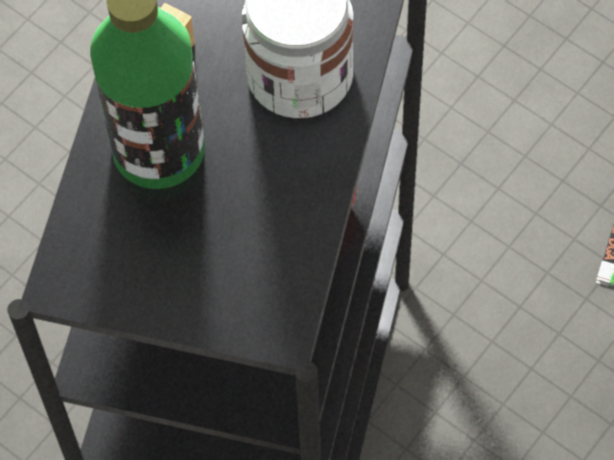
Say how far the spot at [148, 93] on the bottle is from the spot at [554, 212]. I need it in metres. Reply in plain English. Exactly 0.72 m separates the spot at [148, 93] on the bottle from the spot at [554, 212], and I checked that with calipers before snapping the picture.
The stated value is 0.72 m.
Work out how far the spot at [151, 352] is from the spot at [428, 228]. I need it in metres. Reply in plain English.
It comes to 0.51 m.
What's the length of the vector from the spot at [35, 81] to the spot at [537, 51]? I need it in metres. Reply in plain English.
Straight line: 0.44 m.
